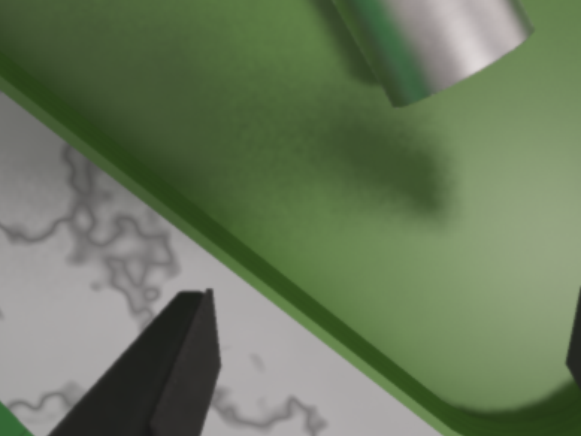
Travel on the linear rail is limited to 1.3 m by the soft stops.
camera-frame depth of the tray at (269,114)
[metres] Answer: 0.121 m.
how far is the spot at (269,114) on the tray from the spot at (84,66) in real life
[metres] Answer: 0.047 m.
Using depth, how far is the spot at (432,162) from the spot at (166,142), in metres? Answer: 0.068 m.
